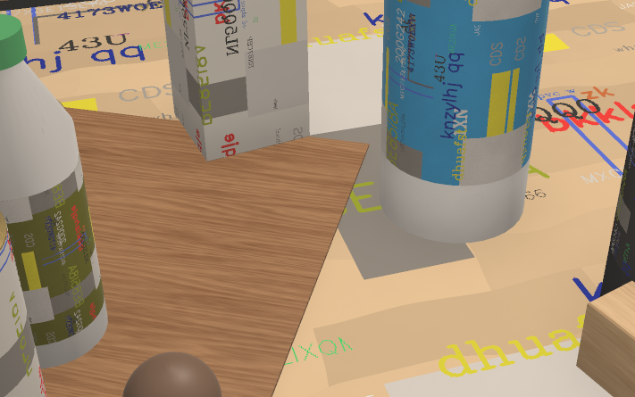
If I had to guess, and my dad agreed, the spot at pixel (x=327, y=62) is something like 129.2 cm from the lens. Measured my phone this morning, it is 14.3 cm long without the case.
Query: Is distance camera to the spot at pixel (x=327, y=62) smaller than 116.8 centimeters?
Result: Yes.
